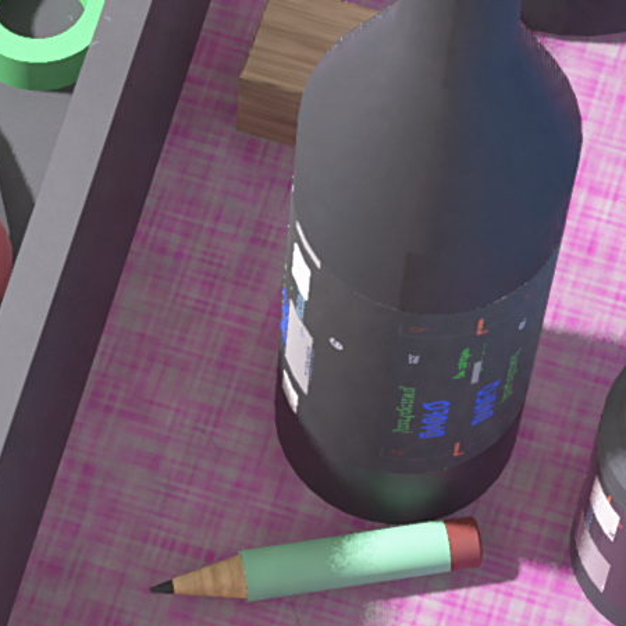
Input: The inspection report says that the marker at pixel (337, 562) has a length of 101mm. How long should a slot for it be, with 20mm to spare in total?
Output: That comes to 121mm.
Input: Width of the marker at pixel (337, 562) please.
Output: 16mm wide.
